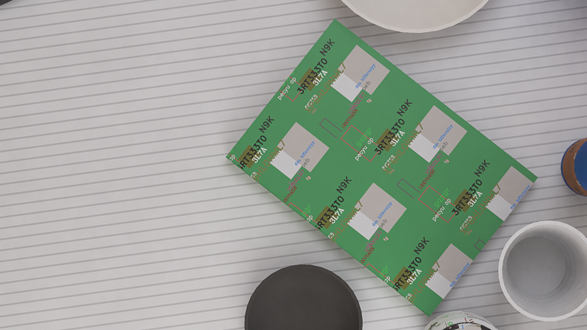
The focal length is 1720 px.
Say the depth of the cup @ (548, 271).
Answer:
1.48 m
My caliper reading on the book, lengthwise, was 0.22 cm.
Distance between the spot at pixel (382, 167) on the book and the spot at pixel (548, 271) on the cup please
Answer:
0.17 m
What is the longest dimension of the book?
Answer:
I think there's been a mix-up: it looks like 0.22 m, not 0.22 cm.
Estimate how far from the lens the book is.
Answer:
1.47 m
